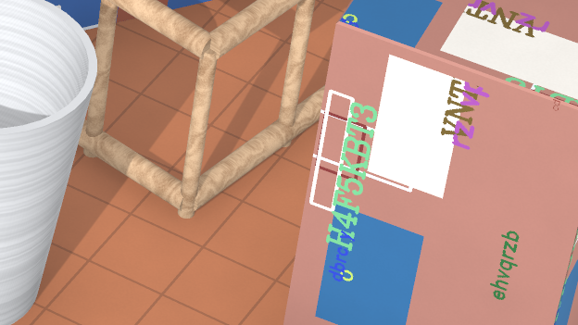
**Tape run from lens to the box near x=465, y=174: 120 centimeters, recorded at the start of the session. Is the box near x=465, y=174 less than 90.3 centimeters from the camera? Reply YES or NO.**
NO.

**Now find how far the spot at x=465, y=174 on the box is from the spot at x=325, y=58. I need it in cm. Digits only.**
21.5

